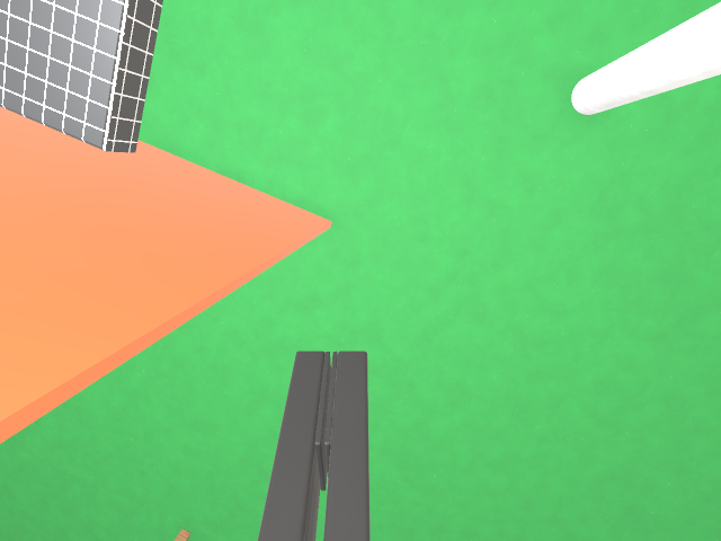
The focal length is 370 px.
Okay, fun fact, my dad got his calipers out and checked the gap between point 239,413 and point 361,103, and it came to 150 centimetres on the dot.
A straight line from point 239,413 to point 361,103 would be 150 centimetres long.
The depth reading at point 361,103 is 135.2 centimetres.
